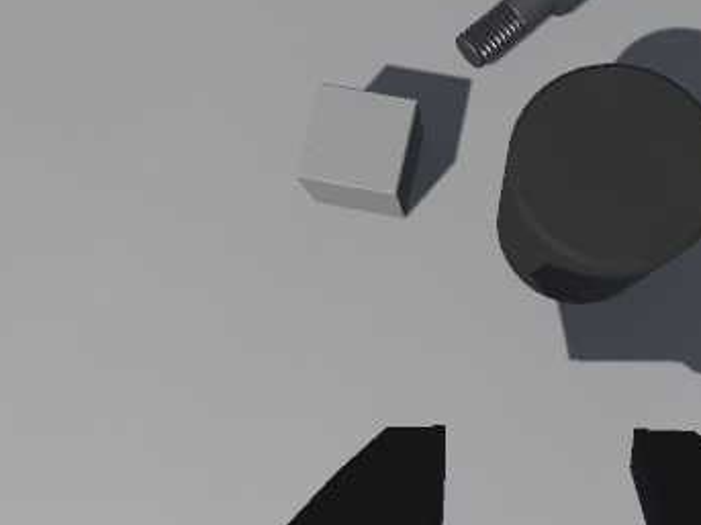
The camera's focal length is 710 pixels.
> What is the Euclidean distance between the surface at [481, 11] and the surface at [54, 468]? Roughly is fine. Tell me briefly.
The distance from the surface at [481, 11] to the surface at [54, 468] is 15 centimeters.
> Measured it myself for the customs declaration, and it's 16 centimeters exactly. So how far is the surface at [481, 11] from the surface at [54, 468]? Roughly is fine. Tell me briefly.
Measured in 3D, the distance from the surface at [481, 11] to the surface at [54, 468] is 16 centimeters.
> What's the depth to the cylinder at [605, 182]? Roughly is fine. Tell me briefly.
The range from the camera to the cylinder at [605, 182] is 12 centimeters.
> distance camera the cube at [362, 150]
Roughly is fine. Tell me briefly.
The camera is separated from the cube at [362, 150] by 16 centimeters.
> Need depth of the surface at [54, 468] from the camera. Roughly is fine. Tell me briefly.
The surface at [54, 468] sits 19 centimeters from the camera.
